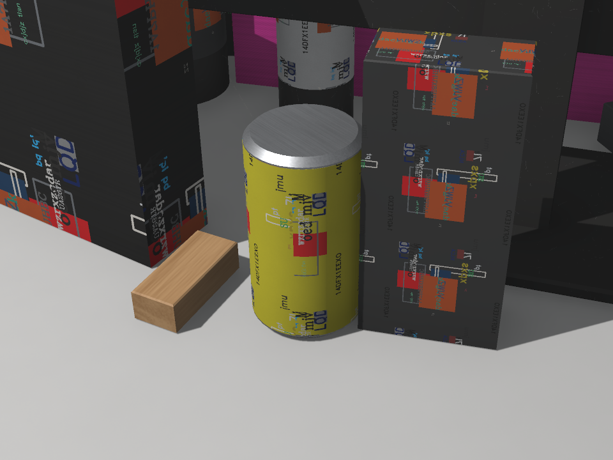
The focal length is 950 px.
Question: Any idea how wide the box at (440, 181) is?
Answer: The box at (440, 181): about 80 millimeters.

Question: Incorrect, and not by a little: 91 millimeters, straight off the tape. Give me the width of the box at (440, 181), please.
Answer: 91 millimeters

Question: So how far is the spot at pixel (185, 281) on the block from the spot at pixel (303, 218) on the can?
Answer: I get 116 millimeters.

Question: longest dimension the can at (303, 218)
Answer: 151 millimeters end to end.

